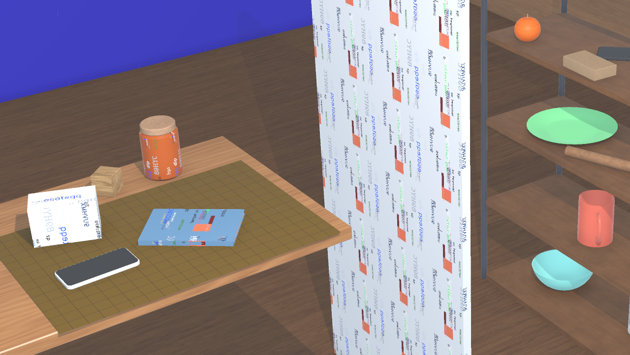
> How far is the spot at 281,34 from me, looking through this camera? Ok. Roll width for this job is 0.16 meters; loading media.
5.23 meters
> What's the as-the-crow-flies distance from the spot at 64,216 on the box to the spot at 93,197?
0.06 meters
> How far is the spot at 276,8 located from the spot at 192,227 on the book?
3 meters
